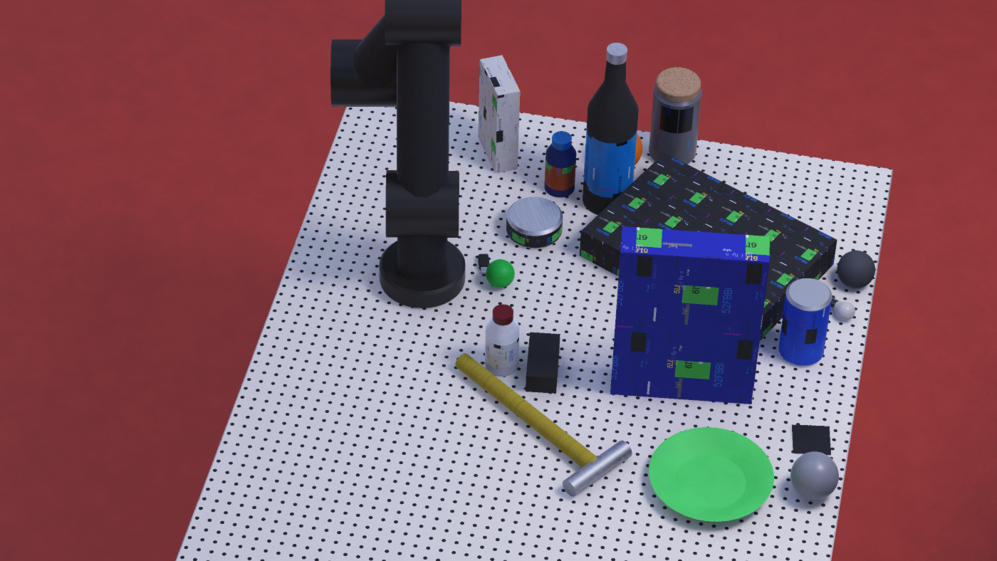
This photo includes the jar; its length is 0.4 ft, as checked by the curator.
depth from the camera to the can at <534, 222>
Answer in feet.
12 ft

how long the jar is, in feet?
0.4 ft

